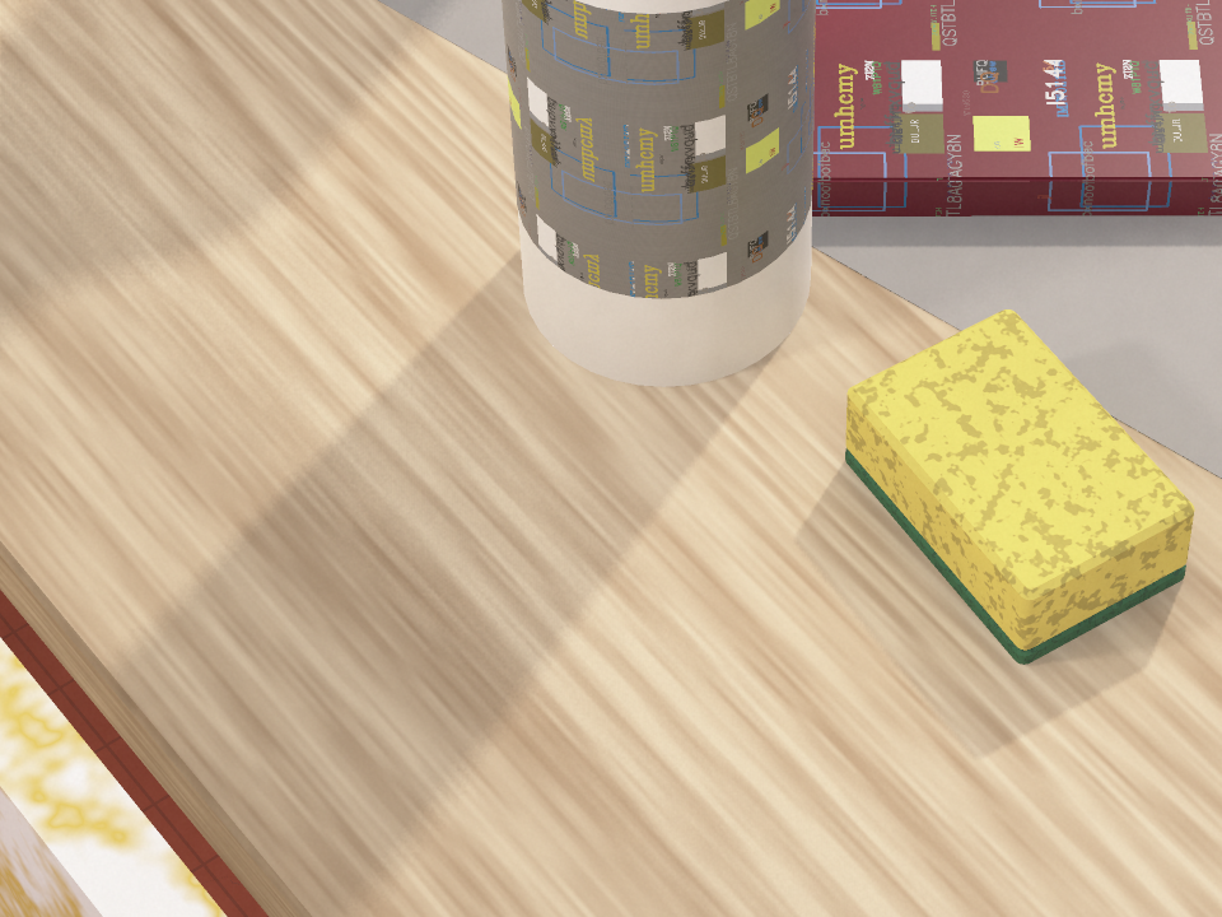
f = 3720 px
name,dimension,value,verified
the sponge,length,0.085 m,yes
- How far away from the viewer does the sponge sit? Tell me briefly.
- Depth: 0.931 m.
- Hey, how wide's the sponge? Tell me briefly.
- 0.059 m wide.
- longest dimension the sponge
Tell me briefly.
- 0.085 m.
